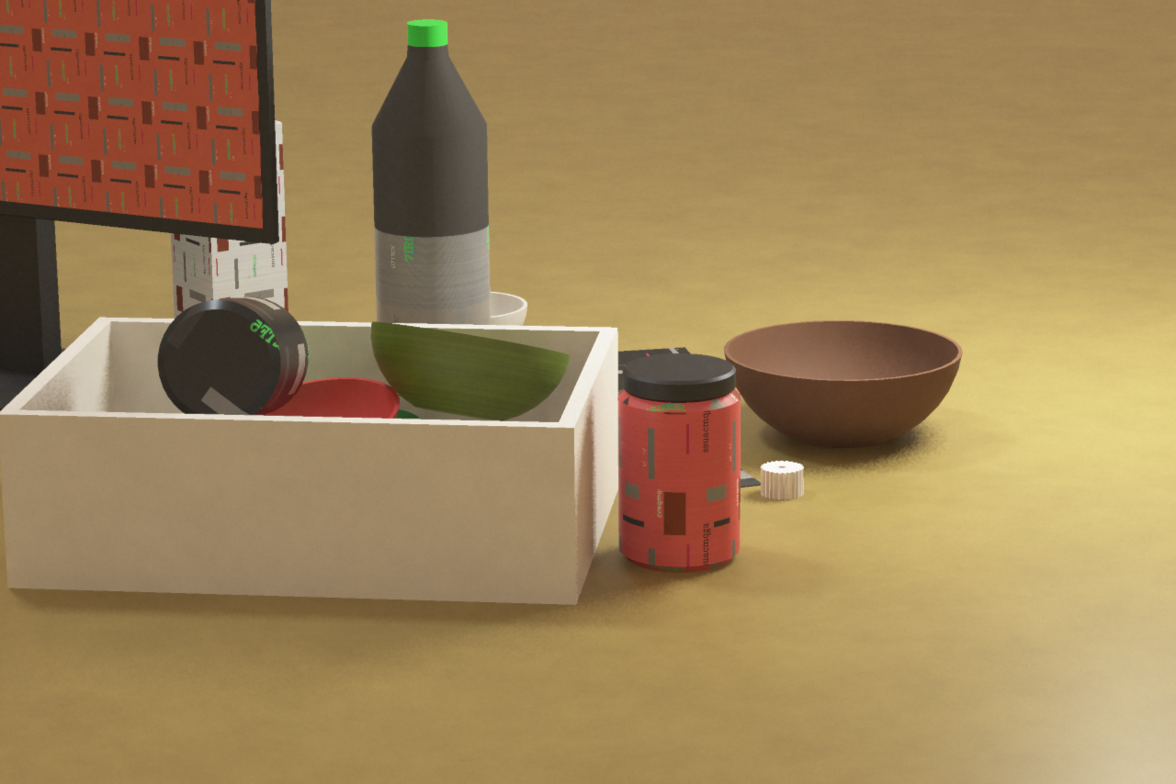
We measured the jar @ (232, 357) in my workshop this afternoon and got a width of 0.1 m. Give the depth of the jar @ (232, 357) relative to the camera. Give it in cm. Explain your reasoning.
Physical span ≈ 10.0 cm (your figure)
Opposite edges: (233, 297), (233, 414)
Span in pixels = 414 − 297 = 117 px
Focal length ≈ 3310 px
Distance from the camera = focal length × physical span ÷ span in pixels = 3310 × 10.0 ÷ 117 = 282.9 cm
